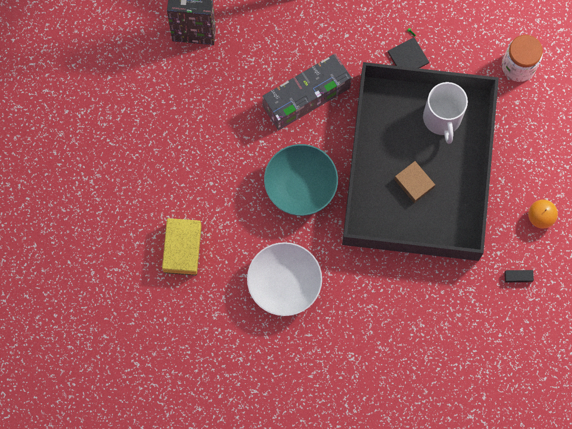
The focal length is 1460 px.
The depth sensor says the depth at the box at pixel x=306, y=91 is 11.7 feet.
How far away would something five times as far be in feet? 58.5 feet.
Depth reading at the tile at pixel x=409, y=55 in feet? 12 feet.
